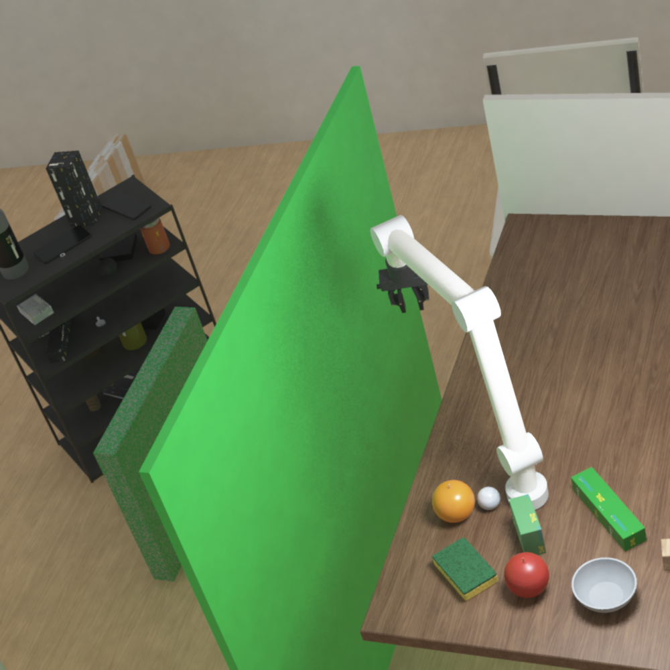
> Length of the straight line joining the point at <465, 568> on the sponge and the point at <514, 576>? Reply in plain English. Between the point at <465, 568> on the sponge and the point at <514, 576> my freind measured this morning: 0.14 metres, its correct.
Straight-line distance, the point at <465, 568> on the sponge to the point at <514, 576>: 0.14 metres.
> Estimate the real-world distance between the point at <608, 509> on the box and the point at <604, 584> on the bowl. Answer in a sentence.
A straight line from the point at <608, 509> on the box to the point at <604, 584> on the bowl would be 0.18 metres long.
